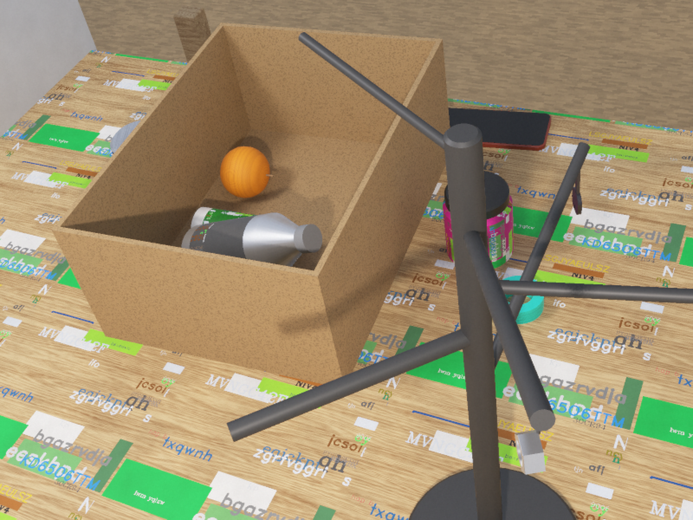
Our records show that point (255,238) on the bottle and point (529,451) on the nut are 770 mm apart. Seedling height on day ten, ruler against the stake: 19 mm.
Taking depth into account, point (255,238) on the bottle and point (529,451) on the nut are 770 mm apart.
